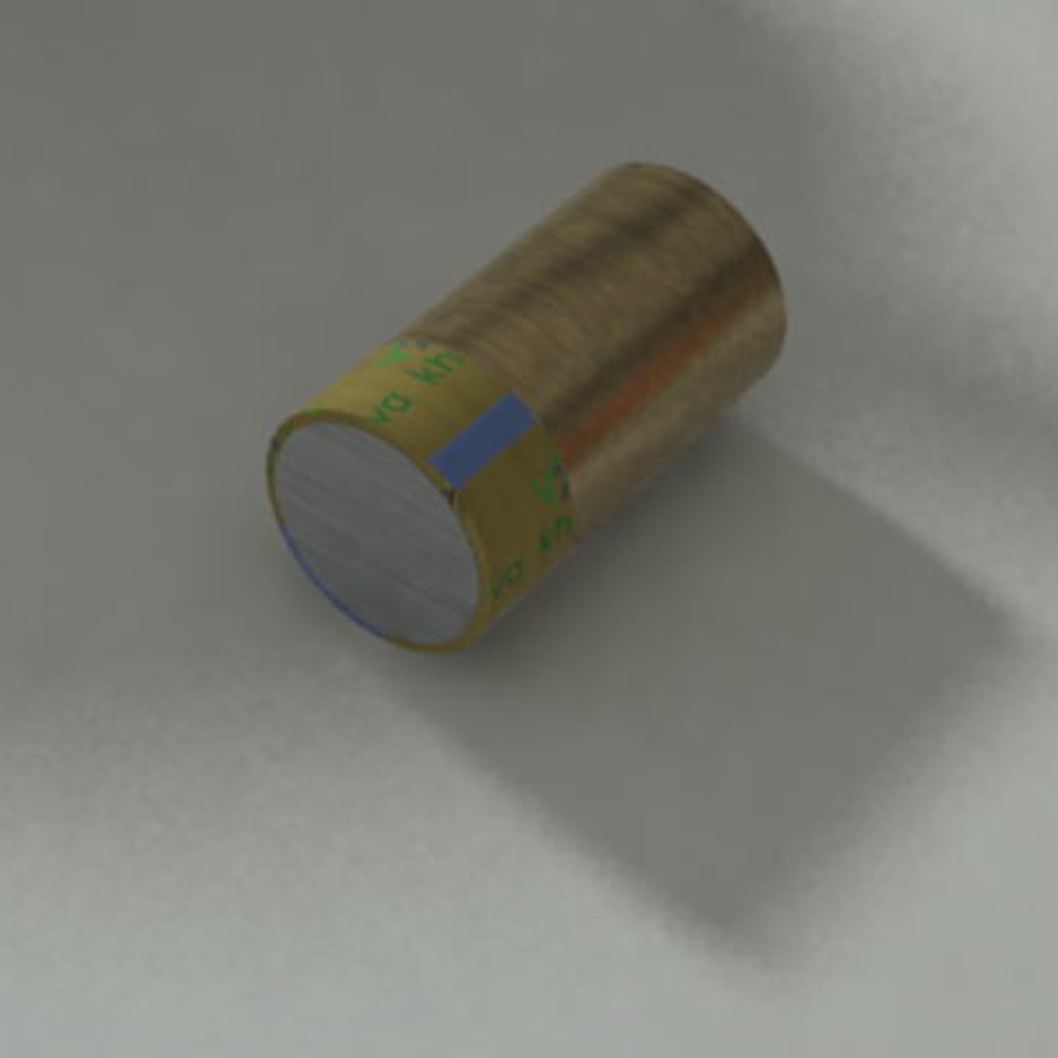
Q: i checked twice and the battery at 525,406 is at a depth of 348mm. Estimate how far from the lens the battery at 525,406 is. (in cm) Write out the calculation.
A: Distance = 34.8 cm (as stated)
So the depth is 34.8 cm.
